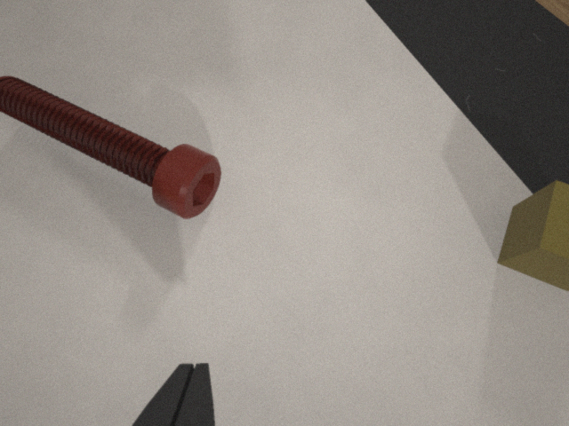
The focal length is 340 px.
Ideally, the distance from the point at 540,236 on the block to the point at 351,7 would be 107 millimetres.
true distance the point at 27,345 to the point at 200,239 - 69 millimetres
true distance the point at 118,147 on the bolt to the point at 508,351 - 148 millimetres
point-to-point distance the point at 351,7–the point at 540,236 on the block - 129 millimetres
